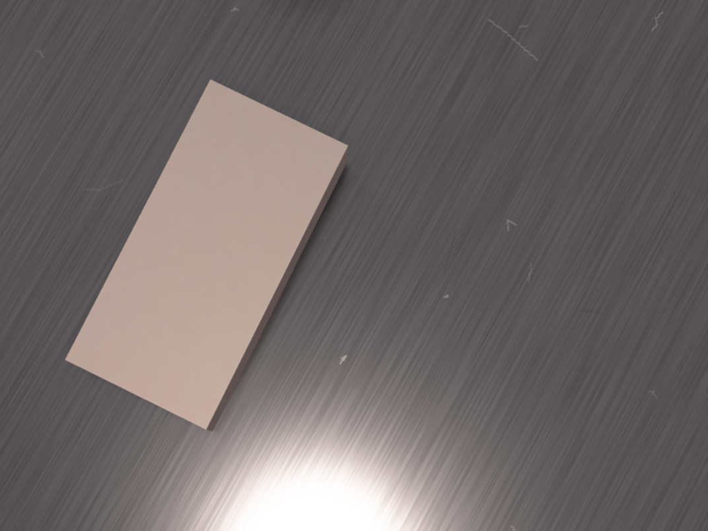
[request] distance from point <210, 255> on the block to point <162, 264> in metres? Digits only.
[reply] 0.016
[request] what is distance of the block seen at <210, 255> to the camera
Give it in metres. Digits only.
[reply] 0.451
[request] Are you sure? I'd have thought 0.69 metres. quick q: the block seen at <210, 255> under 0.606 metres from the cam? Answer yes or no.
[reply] yes
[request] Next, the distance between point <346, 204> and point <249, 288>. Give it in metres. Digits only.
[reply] 0.052
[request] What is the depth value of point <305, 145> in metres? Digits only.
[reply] 0.457
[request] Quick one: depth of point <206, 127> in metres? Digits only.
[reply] 0.457
